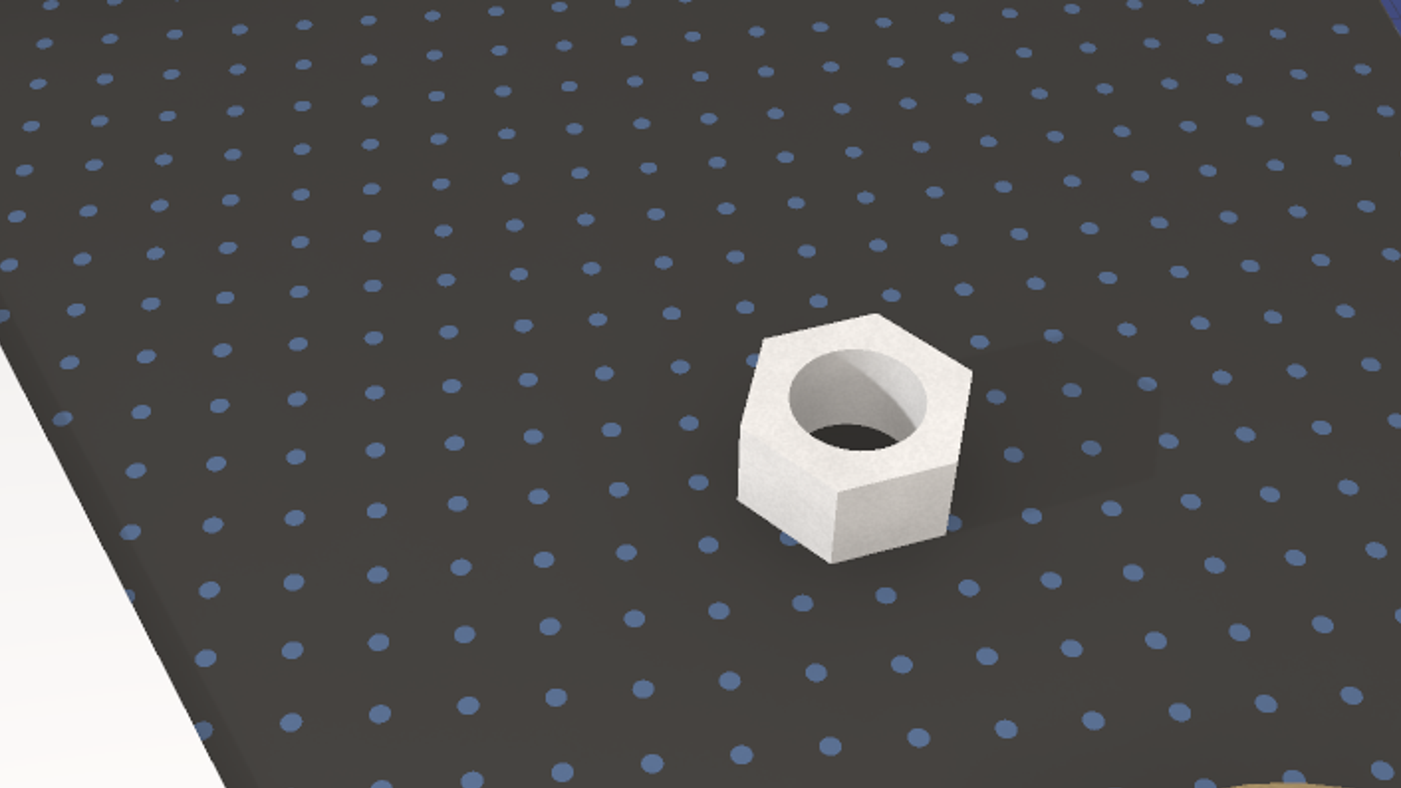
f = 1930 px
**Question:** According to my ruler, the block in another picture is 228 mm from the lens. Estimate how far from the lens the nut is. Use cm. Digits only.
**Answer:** 36.2

